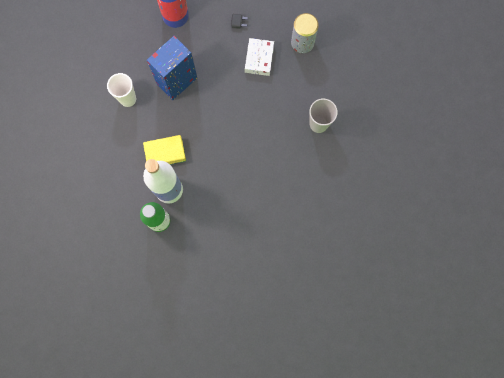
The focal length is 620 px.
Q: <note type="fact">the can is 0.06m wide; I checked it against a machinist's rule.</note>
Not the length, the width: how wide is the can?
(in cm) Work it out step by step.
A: Real span ≈ 6.0 cm (given)
So the width is 6.0 cm.
